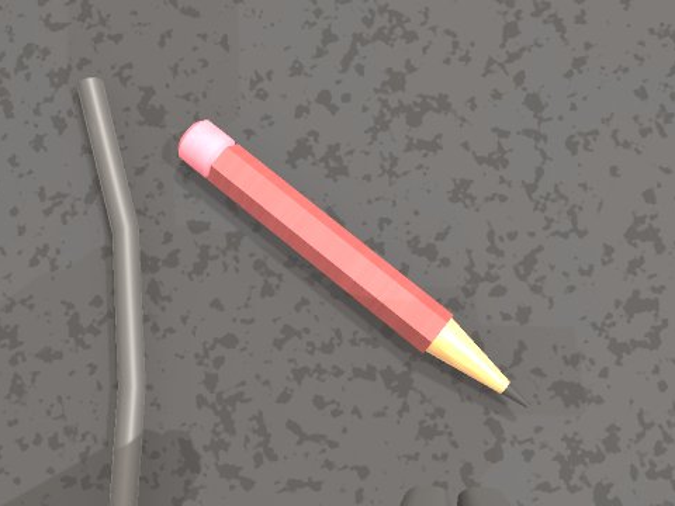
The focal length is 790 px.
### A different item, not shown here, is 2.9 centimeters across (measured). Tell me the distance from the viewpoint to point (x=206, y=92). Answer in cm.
Approx. 17.7 cm.

